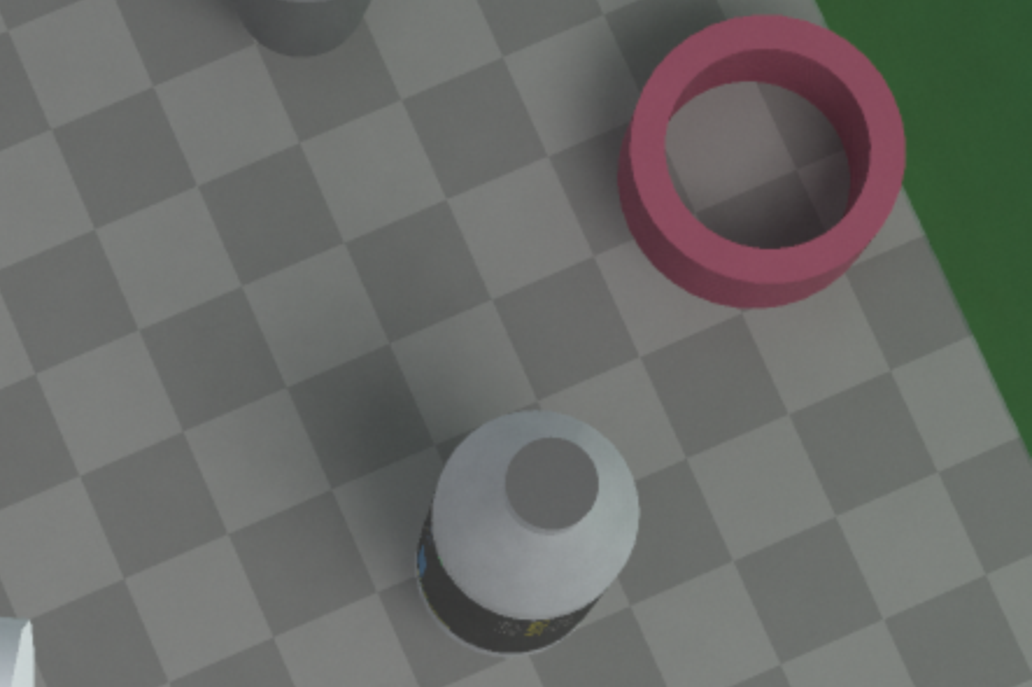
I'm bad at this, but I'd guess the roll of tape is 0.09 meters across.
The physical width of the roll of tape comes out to 0.1 meters.
